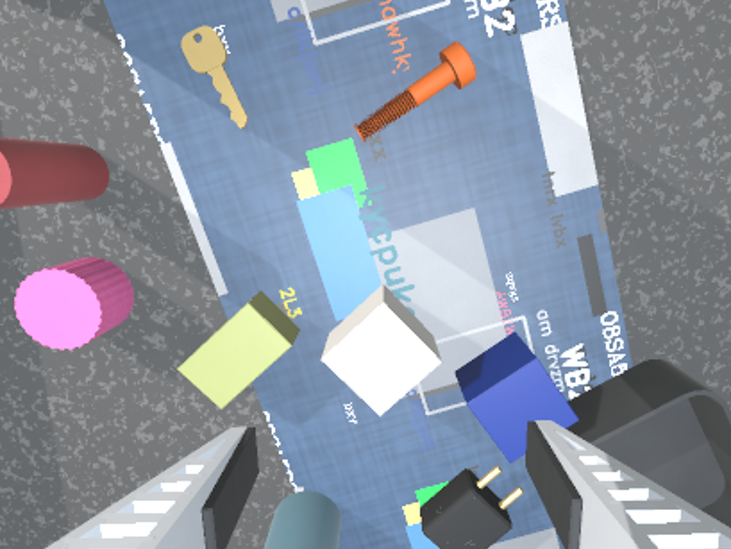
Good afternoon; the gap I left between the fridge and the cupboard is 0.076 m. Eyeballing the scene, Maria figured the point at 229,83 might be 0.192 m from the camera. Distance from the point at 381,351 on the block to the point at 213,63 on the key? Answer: 0.155 m.
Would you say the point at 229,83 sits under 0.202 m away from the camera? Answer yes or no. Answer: No.
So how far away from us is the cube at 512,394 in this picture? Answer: 0.231 m.
